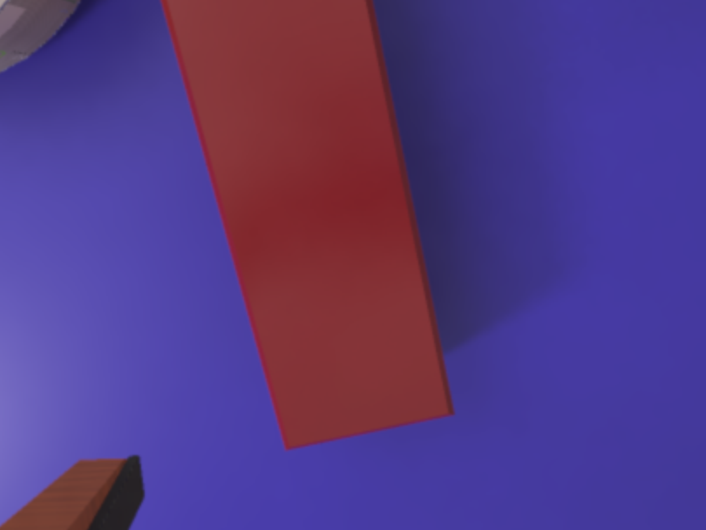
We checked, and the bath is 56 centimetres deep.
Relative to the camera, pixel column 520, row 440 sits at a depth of 17 centimetres.
